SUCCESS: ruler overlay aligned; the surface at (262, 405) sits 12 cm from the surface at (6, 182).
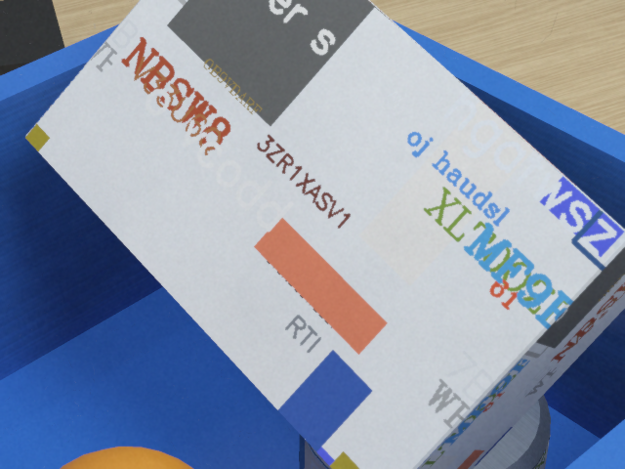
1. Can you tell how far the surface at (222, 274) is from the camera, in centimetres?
42.7 cm
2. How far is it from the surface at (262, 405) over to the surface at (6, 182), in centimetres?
12 cm
